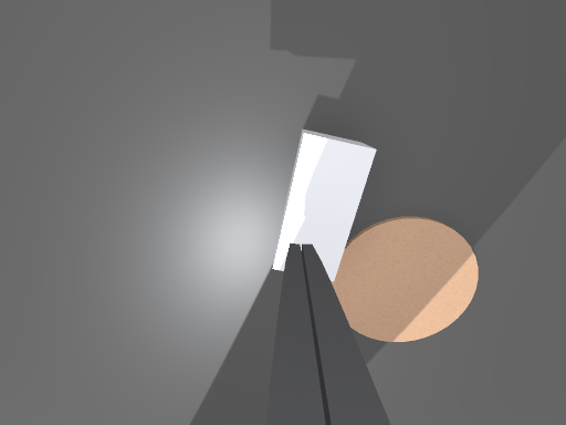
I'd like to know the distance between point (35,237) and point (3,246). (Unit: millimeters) They're about 28 millimetres apart.
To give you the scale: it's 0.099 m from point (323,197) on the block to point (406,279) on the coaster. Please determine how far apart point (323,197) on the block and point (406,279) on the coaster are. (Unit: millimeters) Based on your figure, 99 millimetres.
